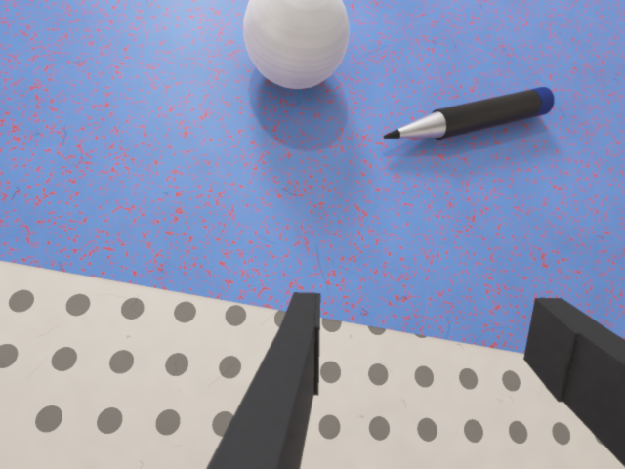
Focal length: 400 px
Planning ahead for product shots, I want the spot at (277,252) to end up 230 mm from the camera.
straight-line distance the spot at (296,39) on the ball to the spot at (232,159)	68 mm
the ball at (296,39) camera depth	193 mm
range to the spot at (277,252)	200 mm
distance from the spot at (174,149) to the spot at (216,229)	50 mm
